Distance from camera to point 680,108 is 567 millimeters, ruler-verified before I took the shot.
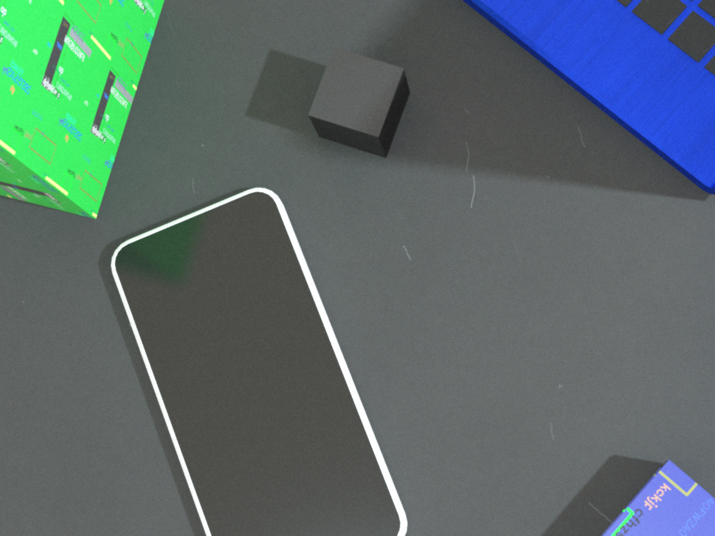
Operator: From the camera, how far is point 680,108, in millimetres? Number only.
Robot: 567
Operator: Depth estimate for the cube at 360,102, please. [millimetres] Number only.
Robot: 564
